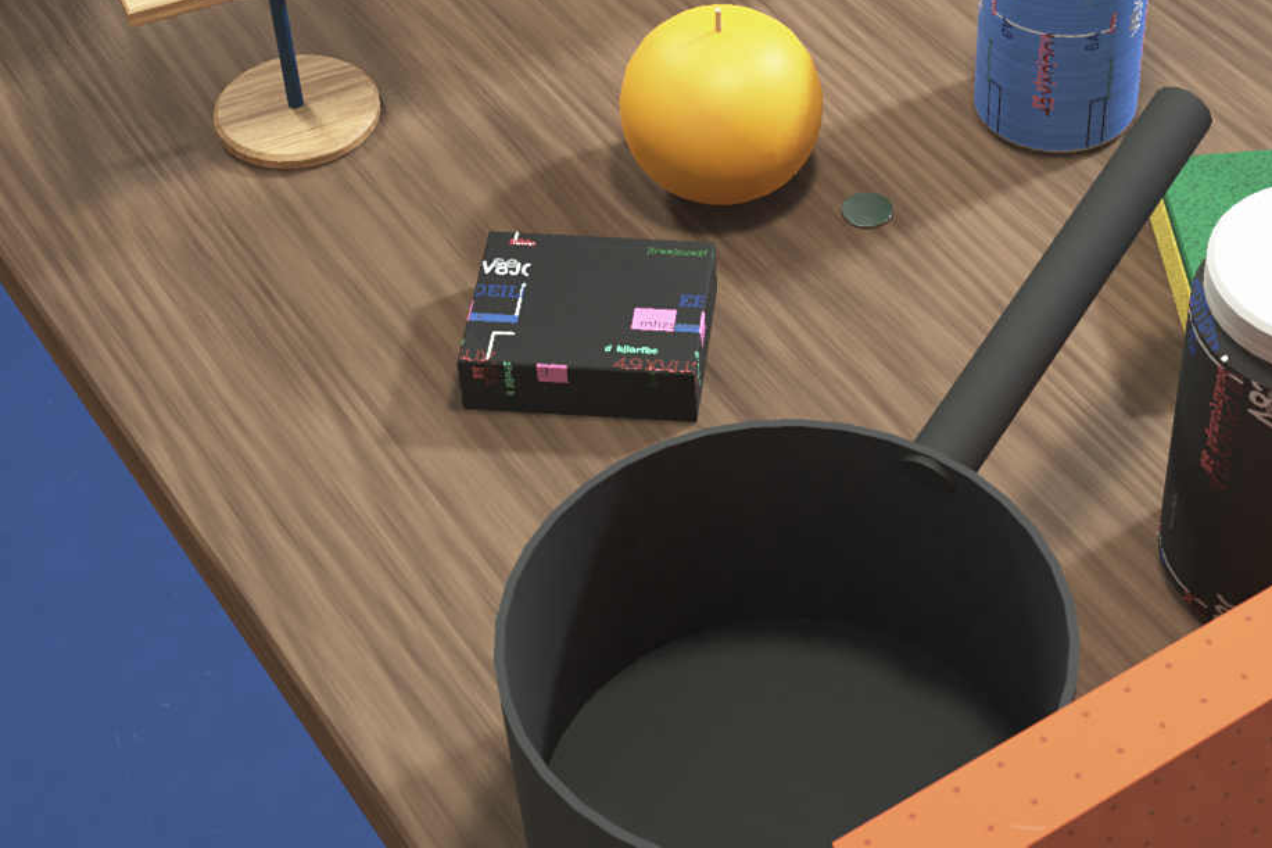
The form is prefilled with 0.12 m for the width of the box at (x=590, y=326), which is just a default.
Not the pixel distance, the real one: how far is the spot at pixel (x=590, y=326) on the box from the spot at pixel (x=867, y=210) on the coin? 0.138 m
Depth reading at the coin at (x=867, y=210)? 1.03 m
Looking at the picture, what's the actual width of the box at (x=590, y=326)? 0.089 m
